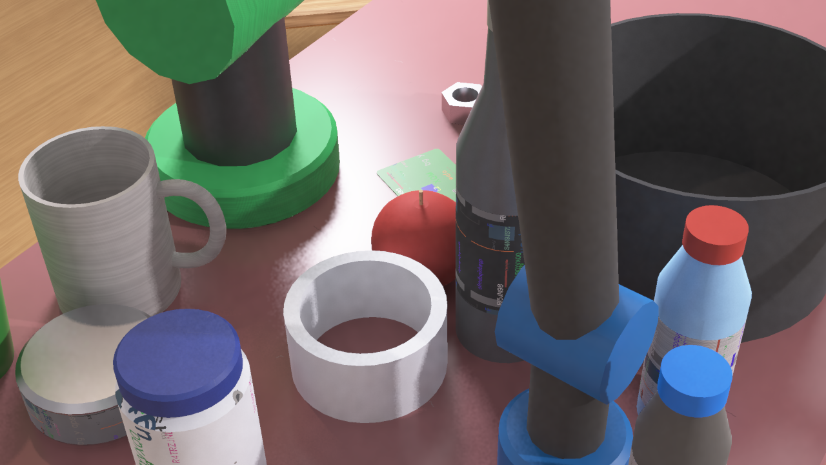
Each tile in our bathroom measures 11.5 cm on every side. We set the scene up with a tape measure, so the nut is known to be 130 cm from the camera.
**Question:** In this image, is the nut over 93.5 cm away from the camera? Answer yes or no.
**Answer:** yes

